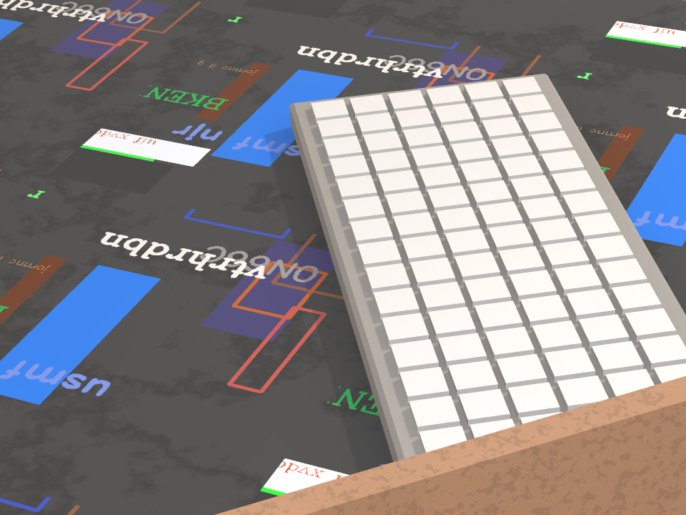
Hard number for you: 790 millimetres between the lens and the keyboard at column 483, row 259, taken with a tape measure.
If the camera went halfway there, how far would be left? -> 395 millimetres
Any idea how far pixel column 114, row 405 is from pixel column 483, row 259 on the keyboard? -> 167 millimetres
